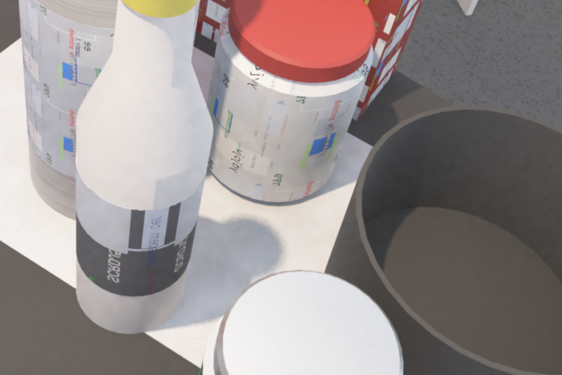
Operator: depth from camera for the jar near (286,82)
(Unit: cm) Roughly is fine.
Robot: 46
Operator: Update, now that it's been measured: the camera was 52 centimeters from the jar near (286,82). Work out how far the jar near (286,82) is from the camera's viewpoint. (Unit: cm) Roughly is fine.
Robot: 52
